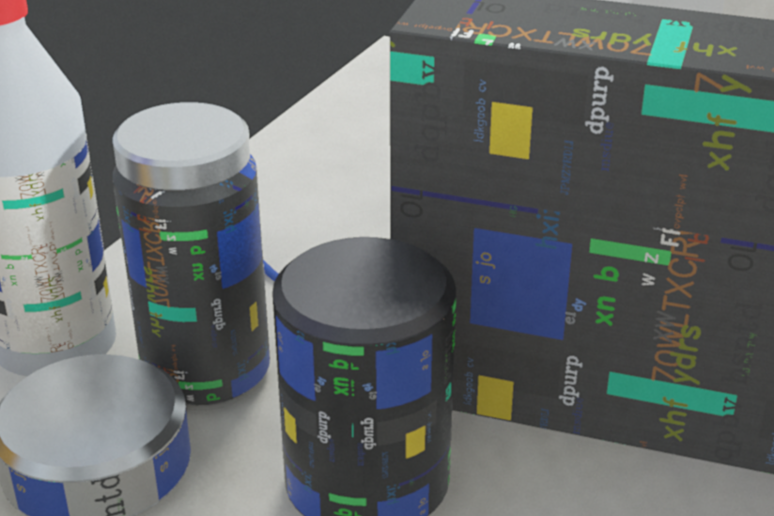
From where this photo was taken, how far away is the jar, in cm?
54.8

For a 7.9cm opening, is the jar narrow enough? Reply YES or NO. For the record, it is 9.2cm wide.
NO.

